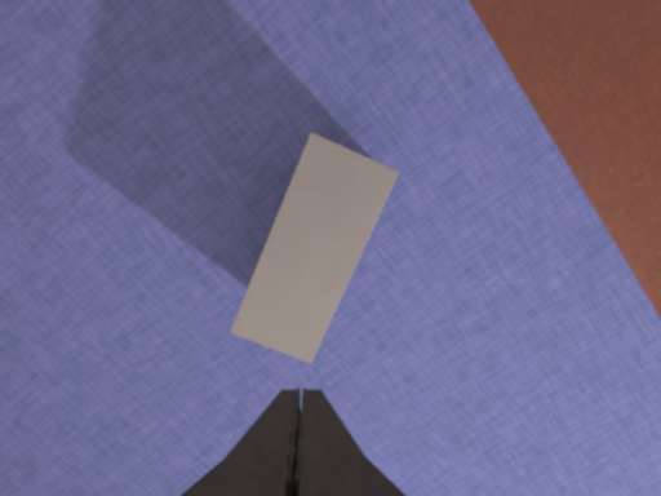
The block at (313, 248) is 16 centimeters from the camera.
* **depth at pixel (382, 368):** 23.2 centimeters
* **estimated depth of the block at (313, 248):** 16 centimeters
